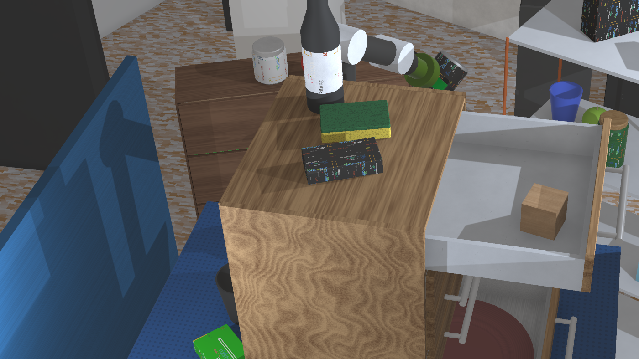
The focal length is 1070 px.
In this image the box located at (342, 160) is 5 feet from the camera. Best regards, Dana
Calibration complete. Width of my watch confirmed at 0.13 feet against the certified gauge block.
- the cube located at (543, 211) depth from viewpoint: 5 feet
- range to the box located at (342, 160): 5 feet
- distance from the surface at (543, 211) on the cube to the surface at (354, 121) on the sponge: 1 foot
